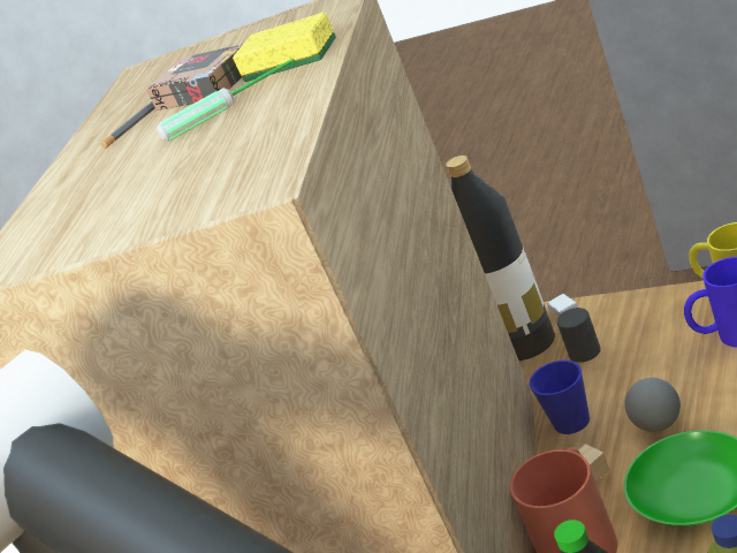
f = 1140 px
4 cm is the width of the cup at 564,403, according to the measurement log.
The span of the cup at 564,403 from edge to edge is 4 cm.
